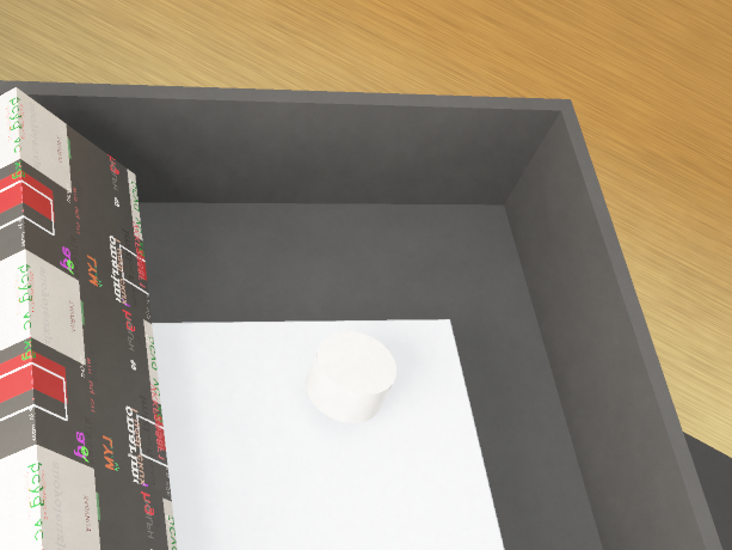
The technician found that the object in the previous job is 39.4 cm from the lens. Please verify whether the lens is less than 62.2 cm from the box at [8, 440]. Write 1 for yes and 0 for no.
1
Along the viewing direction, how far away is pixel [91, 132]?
53.5 cm.
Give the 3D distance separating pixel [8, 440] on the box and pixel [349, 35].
34.2 cm.
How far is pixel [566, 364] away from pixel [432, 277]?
7.3 cm.
